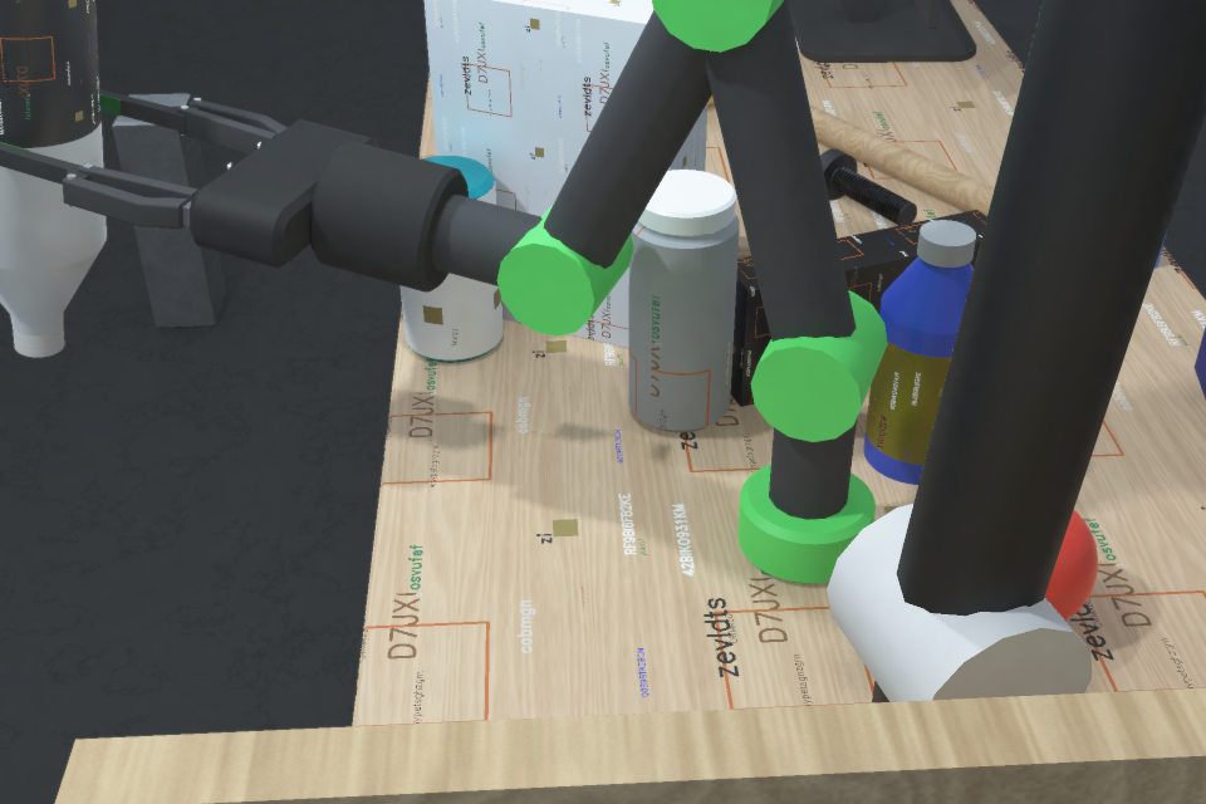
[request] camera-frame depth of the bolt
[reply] Approx. 1098 mm
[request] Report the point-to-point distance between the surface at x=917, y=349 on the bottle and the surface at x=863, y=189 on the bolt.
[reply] Approx. 339 mm
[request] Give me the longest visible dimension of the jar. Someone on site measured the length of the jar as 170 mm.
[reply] 170 mm
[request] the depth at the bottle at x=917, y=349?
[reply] Approx. 847 mm
